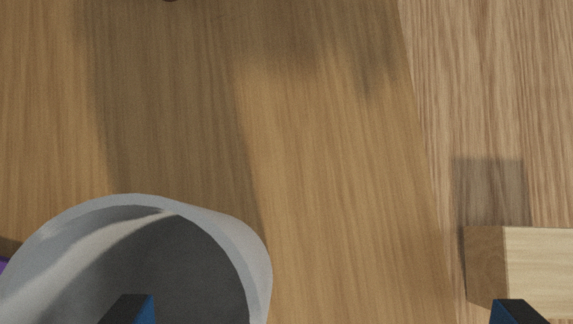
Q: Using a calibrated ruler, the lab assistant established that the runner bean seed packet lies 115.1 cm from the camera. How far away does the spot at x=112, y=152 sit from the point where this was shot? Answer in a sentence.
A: The spot at x=112, y=152 has a depth from the camera of 20.7 cm.
